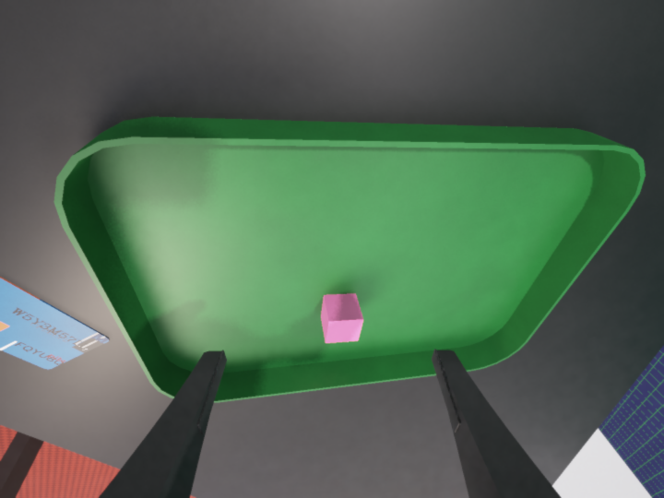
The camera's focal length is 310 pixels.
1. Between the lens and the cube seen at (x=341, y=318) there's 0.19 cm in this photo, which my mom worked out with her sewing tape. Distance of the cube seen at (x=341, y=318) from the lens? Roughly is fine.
I think there's been a mix-up: it looks like 0.19 m, not 0.19 cm.
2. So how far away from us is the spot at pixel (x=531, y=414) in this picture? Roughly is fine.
approximately 0.43 m
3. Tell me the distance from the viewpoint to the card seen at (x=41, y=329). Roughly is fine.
approximately 0.18 m
